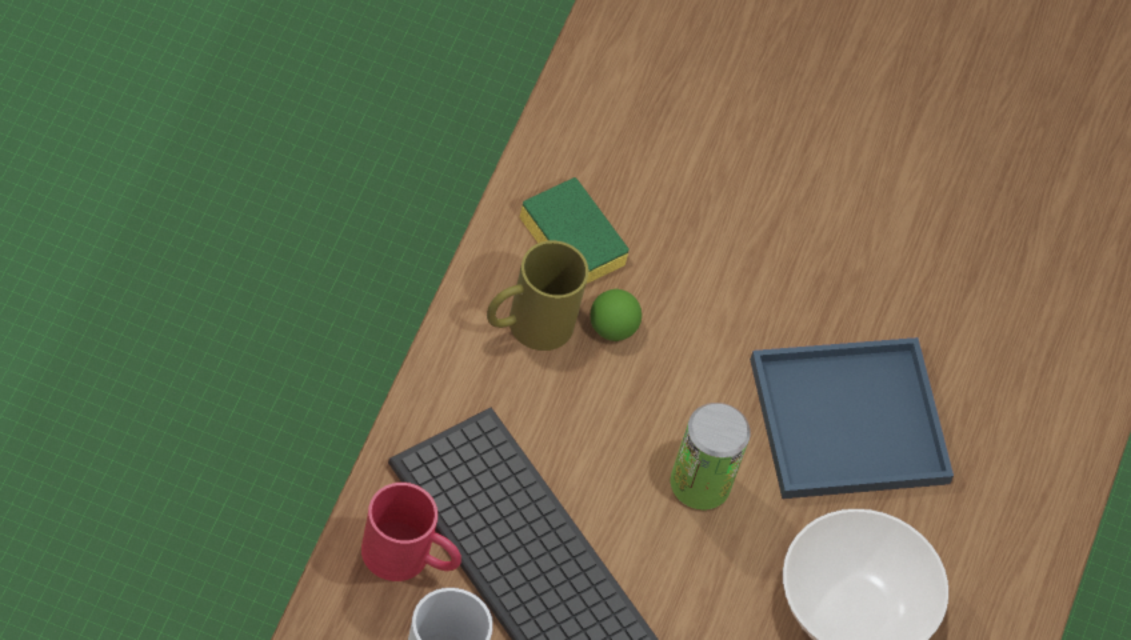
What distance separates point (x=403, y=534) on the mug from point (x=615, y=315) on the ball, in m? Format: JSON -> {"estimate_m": 0.34}
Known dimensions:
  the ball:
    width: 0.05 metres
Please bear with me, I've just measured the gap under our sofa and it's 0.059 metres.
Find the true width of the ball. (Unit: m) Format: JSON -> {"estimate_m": 0.05}
